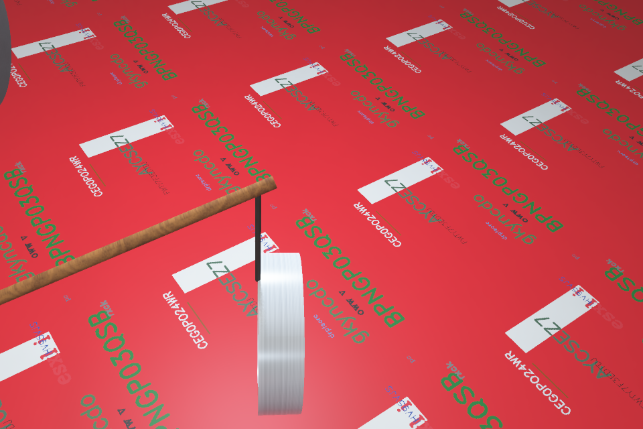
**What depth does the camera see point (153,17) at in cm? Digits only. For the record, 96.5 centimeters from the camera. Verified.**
96.5

